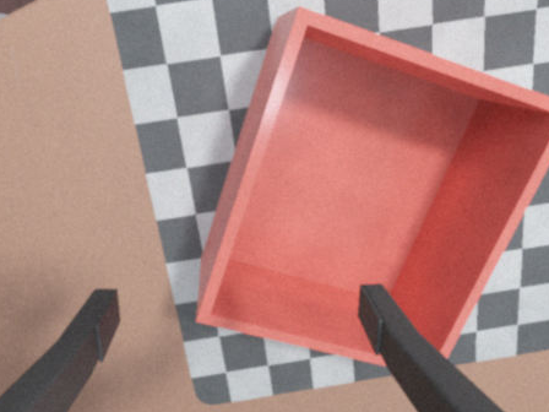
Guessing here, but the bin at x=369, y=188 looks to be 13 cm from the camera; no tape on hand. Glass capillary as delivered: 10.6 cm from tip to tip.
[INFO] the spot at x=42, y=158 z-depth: 31.5 cm
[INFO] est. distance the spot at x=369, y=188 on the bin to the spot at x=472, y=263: 9 cm
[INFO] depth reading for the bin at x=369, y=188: 34.9 cm
